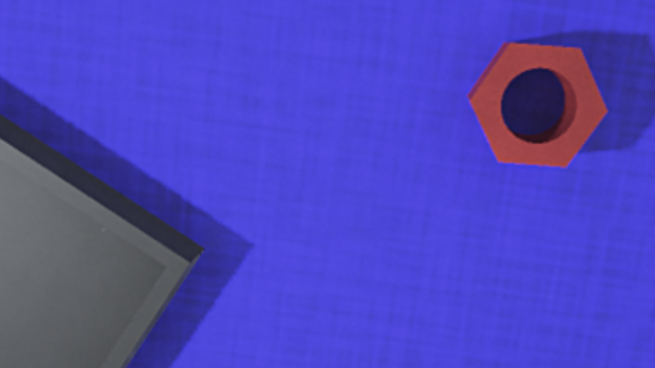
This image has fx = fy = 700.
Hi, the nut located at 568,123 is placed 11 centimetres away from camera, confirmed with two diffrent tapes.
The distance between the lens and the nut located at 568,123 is 11 centimetres.
